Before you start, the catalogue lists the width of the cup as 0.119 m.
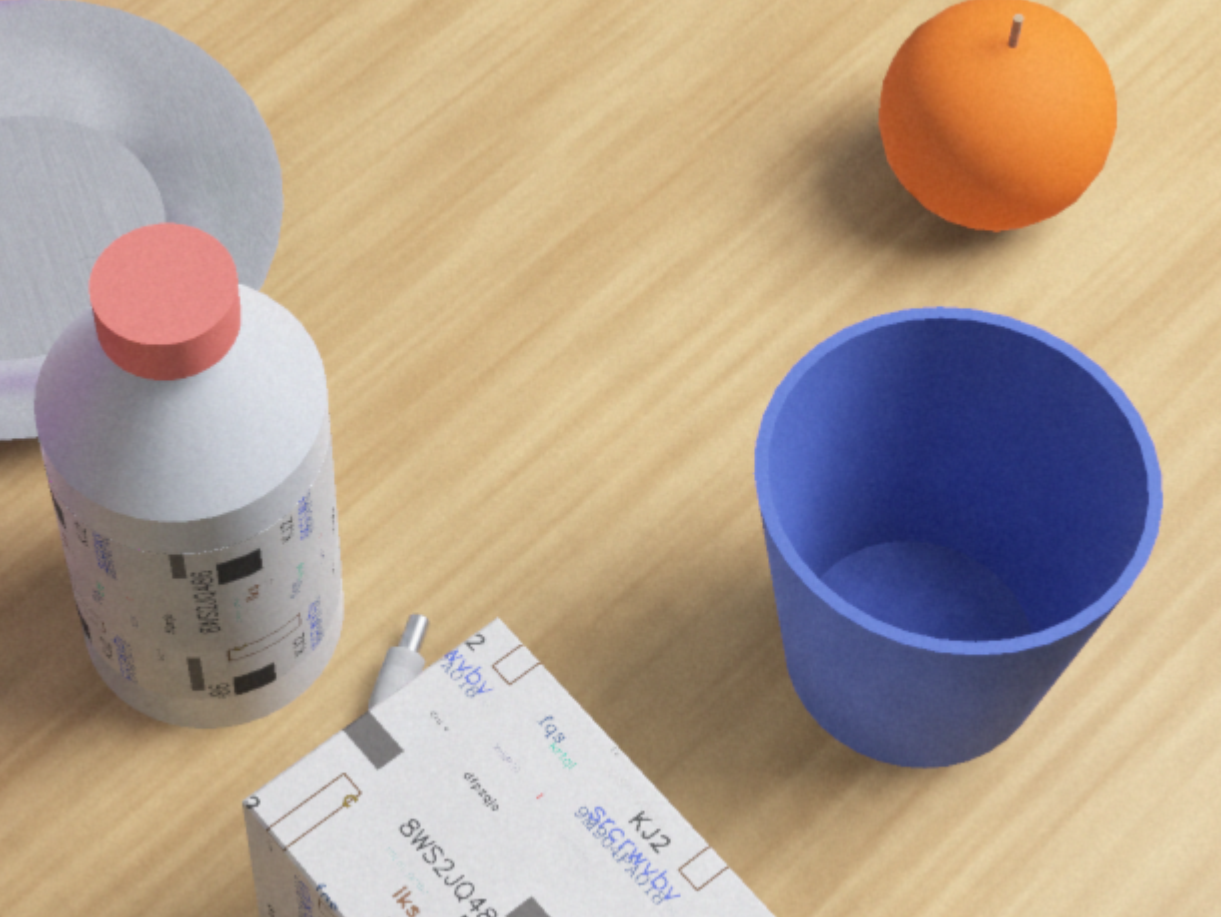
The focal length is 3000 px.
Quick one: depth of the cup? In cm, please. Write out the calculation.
True size ≈ 11.9 cm, as given
Edge pixels: (771, 397), (1083, 644)
Apparent size = sqrt((1083 - 771)^2 + (644 - 397)^2) = 398 px
Distance from the camera = focal length * true size / apparent size = 3000 * 11.9 / 398 = 89.7 cm
